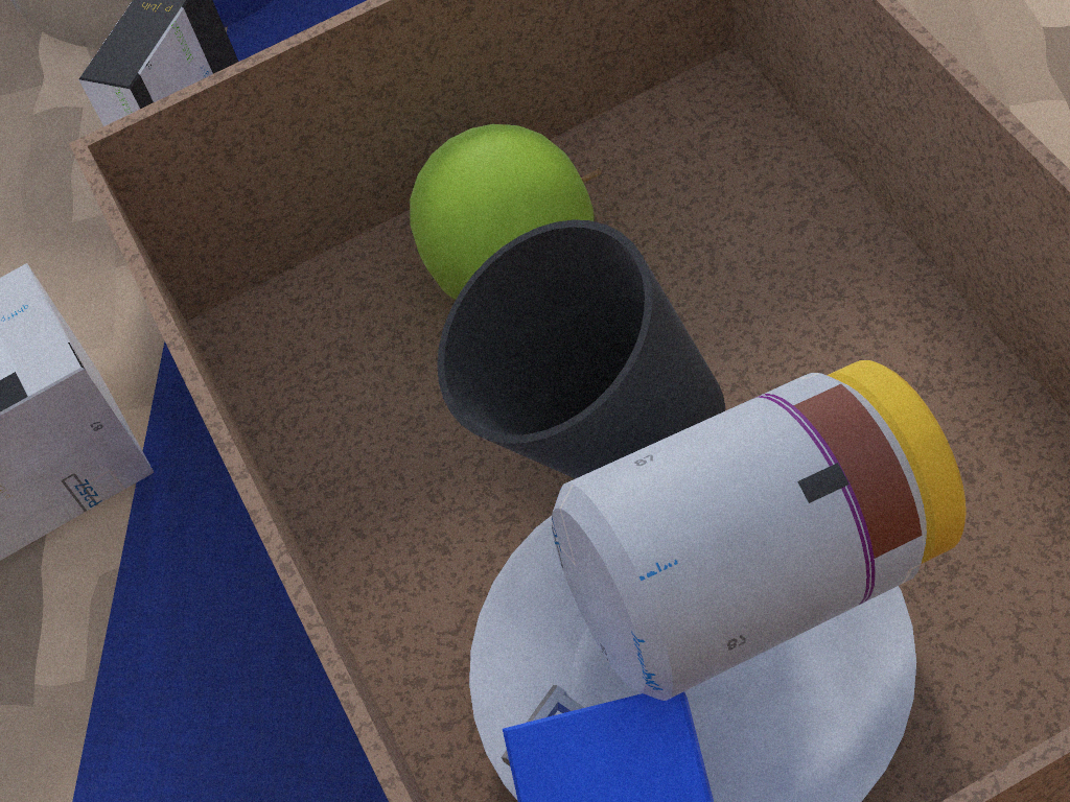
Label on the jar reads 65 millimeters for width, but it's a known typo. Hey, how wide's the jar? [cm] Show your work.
Distance from the camera: about 53.1 cm
Endpoints: (710, 418), (813, 627)
Size in pixels = sqrt((813 - 710)^2 + (627 - 418)^2) = 233 px
Focal length: about 1680 px
Actual size = distance from the camera * size in pixels / focal length = 53.1 * 233 / 1680 = 7.4 cm
